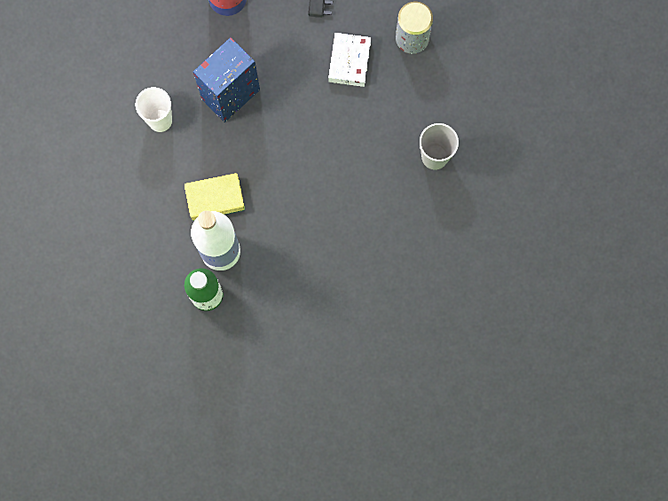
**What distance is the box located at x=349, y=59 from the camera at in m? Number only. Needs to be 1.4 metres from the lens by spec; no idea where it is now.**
2.78

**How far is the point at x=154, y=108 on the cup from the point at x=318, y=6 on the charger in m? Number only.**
0.38

